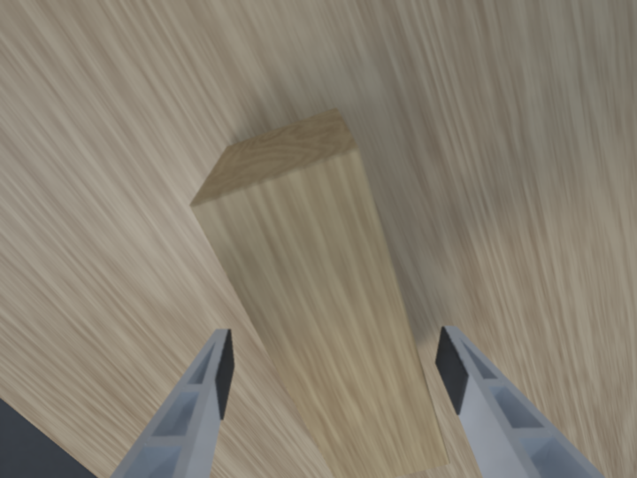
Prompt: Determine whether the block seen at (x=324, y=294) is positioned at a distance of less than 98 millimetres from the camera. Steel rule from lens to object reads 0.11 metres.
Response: No.

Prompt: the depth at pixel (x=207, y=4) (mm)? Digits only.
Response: 128

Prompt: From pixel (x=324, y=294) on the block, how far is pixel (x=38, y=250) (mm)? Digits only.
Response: 130

